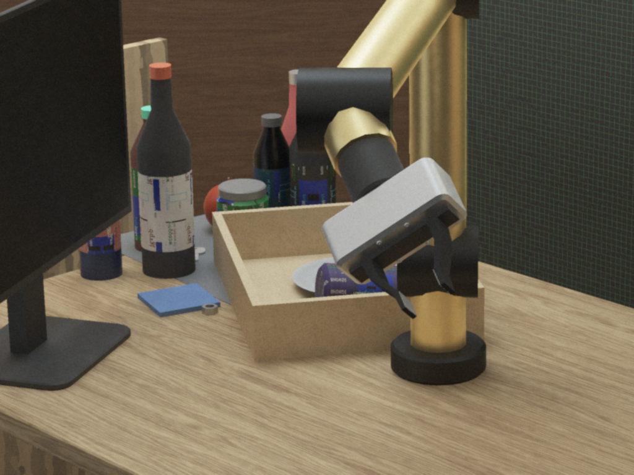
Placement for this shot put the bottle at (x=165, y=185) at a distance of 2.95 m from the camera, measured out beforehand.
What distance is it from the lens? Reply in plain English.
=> The bottle at (x=165, y=185) sits 2.95 m from the camera.
